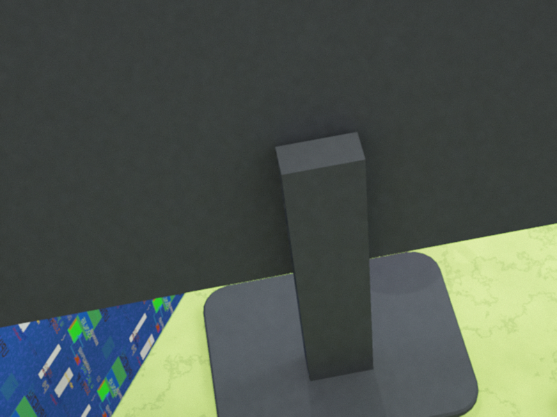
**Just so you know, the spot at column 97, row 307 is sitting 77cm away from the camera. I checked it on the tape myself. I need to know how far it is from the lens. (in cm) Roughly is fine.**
77cm

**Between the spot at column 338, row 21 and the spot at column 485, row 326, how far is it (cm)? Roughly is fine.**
39cm

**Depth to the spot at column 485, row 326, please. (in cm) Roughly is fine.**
89cm

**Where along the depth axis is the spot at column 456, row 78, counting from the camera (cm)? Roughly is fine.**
64cm

